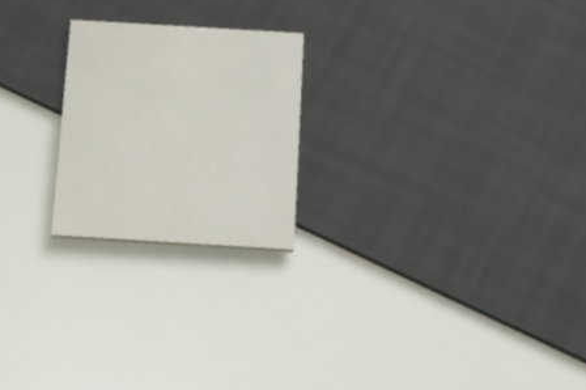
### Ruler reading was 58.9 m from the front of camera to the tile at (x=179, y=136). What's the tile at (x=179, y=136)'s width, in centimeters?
roughly 5.6 cm

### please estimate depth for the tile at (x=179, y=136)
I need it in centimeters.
58.9 m can't be right. It looks like about 58.9 cm.

